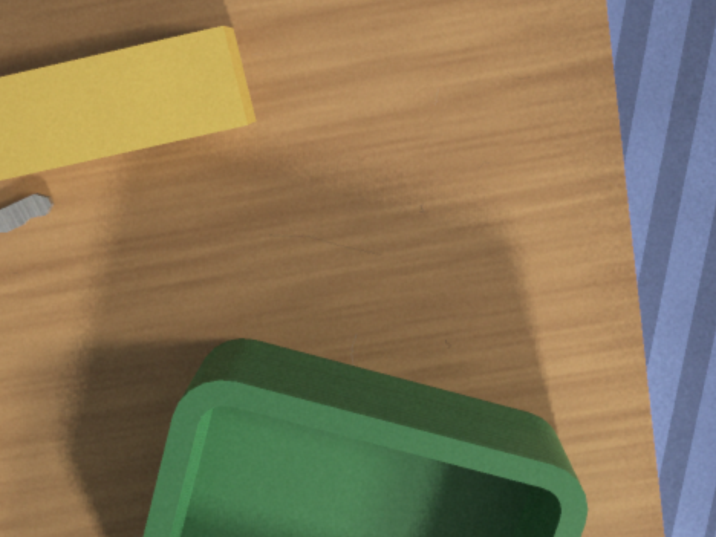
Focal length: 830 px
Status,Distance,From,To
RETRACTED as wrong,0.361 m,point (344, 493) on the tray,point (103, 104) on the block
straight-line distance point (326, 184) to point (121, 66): 0.064 m
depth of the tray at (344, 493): 0.257 m
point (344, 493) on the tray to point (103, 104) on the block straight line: 0.134 m
